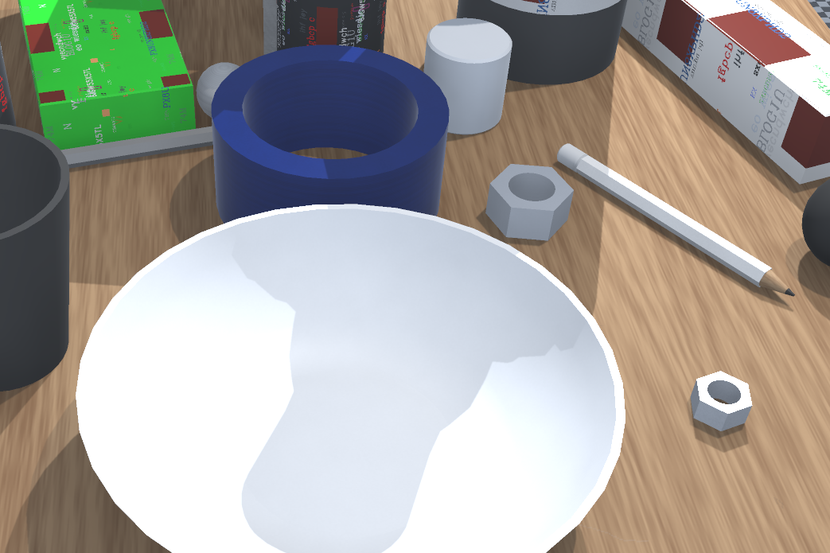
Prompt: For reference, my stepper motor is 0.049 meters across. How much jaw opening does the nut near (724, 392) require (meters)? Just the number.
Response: 0.022

